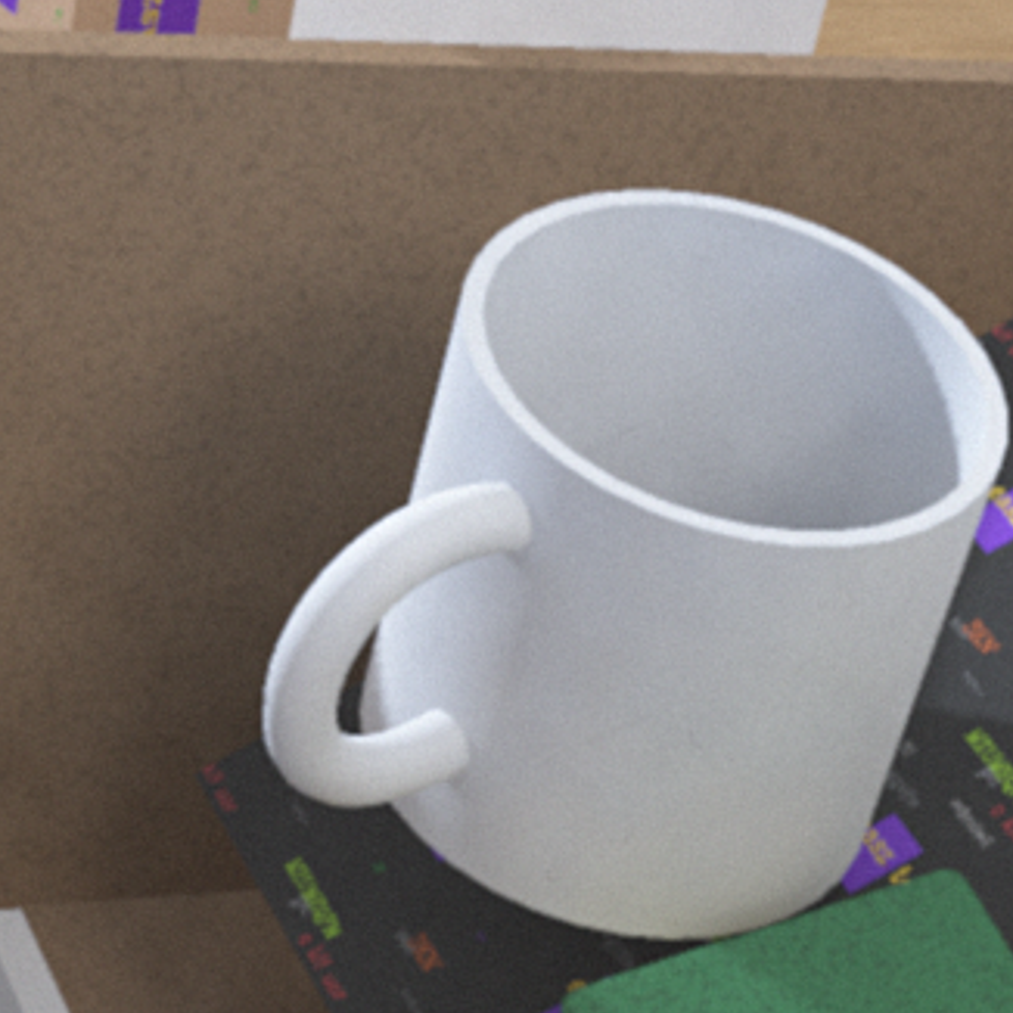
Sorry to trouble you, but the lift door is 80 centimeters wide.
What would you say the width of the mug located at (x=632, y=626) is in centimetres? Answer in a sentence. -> Measured across, the mug located at (x=632, y=626) comes to 7.9 cm.
